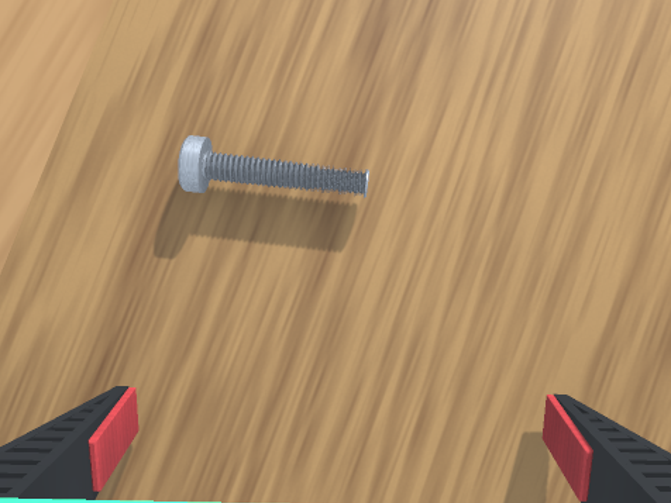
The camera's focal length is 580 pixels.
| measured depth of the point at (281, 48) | 16.4 cm |
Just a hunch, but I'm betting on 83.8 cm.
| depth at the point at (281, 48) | 16.4 cm |
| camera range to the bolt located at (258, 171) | 15.3 cm |
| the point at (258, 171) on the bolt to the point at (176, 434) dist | 7.7 cm |
